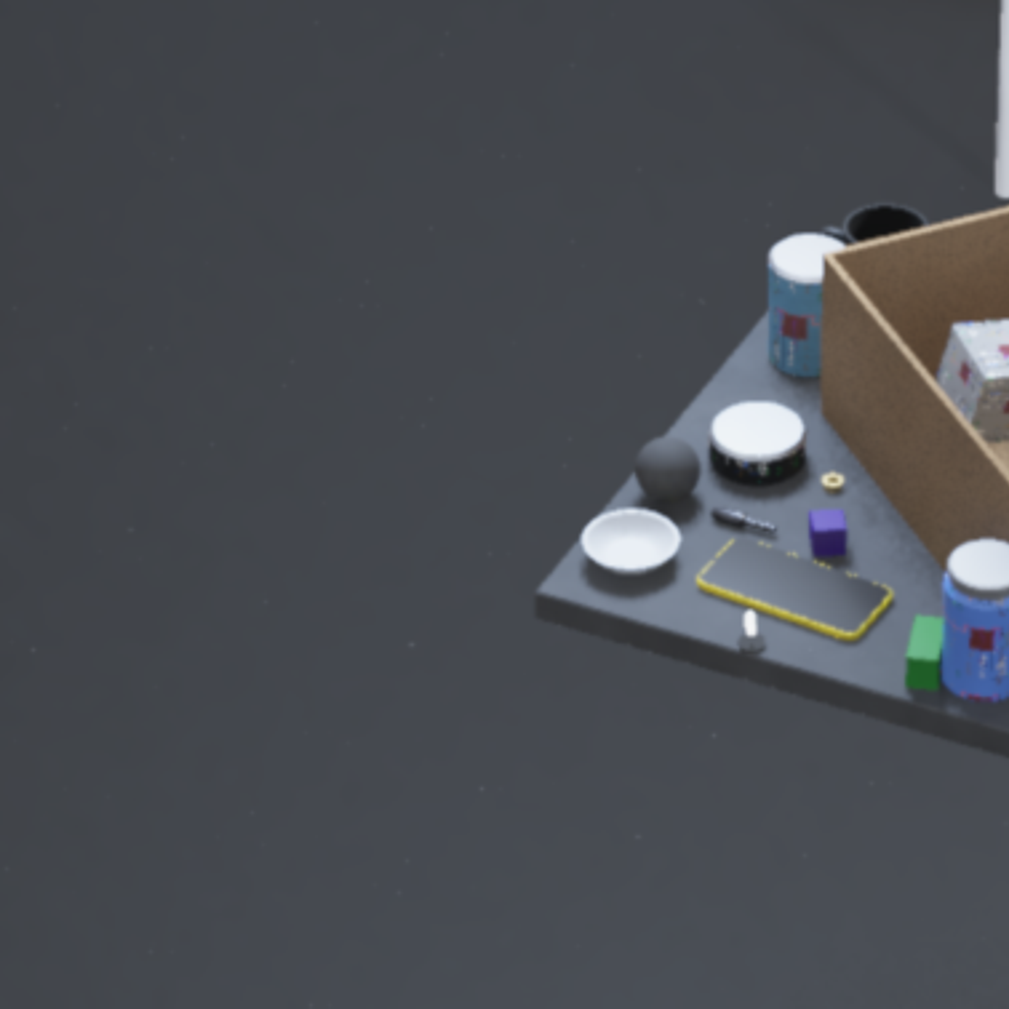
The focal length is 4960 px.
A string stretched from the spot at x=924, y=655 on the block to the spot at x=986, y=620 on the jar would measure 0.08 m.
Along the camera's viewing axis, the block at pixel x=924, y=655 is 4.06 m out.
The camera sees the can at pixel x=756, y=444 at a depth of 4.29 m.
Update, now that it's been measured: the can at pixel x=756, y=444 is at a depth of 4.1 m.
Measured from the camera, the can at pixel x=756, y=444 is 4.1 m away.
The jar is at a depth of 3.83 m.
